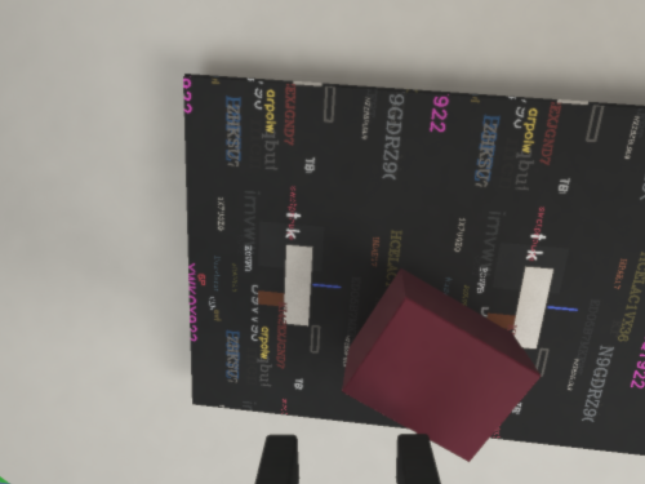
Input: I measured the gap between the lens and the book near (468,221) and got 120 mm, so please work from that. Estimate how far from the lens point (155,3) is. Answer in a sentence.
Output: That's 130 mm.
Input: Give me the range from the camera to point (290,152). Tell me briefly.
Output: 122 mm from the camera.
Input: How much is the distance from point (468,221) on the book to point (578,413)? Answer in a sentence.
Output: I get 69 mm.
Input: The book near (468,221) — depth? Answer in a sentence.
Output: That's given as 120 mm.
